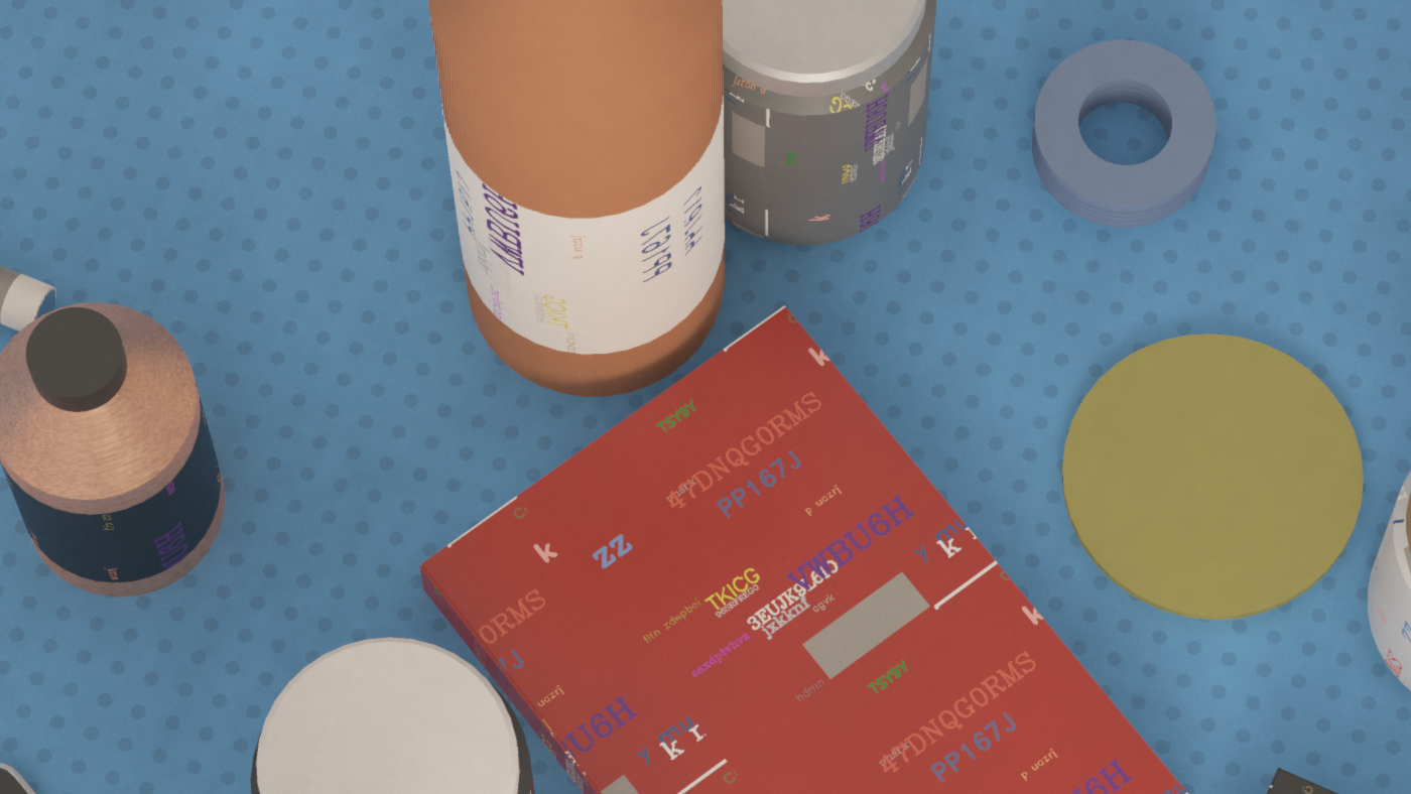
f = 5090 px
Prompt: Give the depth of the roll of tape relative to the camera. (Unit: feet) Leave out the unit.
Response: 5.7

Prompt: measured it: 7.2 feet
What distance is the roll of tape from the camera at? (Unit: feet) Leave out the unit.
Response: 7.2

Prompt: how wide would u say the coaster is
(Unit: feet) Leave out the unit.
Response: 0.4

